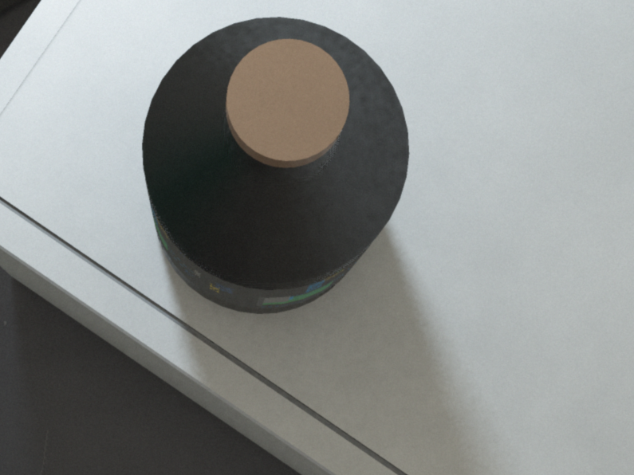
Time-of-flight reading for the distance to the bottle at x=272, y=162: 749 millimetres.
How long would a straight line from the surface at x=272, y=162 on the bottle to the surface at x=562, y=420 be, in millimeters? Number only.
339
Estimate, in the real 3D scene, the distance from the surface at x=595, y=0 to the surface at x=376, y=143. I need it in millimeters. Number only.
257
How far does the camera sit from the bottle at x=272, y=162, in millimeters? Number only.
749
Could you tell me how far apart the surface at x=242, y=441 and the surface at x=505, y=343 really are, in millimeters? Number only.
488
